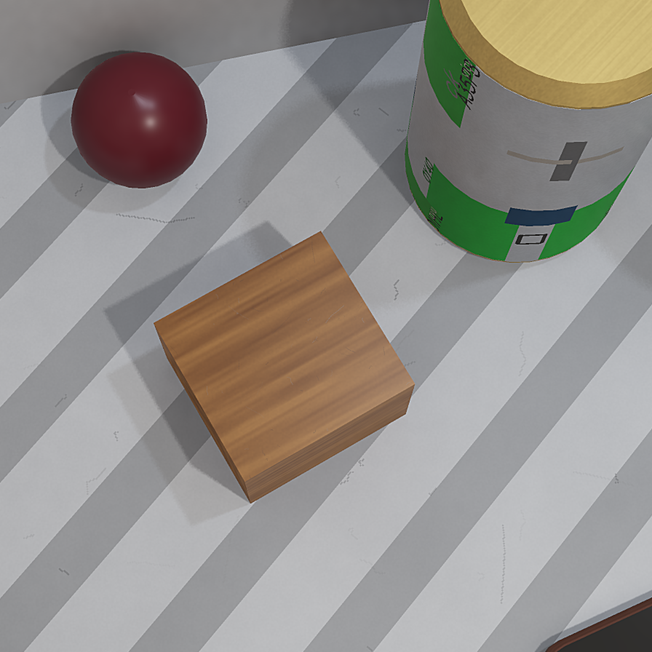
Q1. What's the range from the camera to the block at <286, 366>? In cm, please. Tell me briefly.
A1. The range from the camera to the block at <286, 366> is 39.4 centimetres.

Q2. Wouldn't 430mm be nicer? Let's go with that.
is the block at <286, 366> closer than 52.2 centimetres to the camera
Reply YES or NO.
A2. YES

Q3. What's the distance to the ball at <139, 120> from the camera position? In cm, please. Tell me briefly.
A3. The z-distance from the camera to the ball at <139, 120> is 41.4 centimetres.

